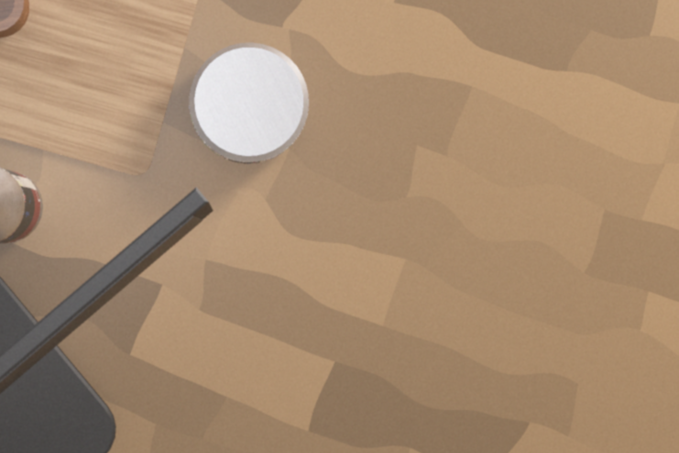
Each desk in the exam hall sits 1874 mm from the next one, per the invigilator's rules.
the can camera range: 965 mm
